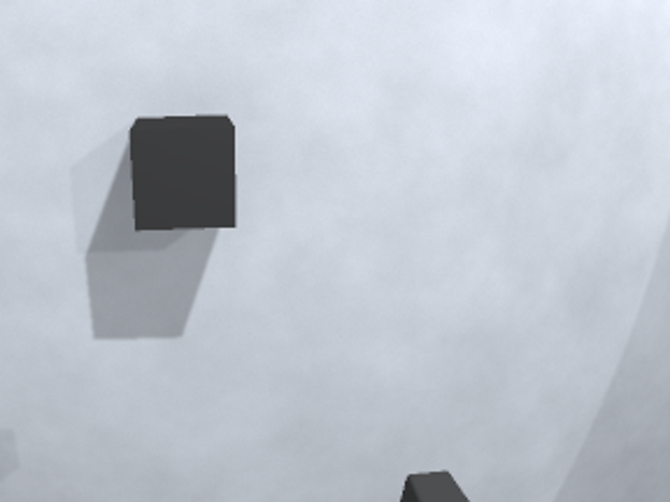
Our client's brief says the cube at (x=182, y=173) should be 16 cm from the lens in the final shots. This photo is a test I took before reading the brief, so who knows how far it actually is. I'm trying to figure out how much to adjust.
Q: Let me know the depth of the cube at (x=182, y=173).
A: 19.8 cm
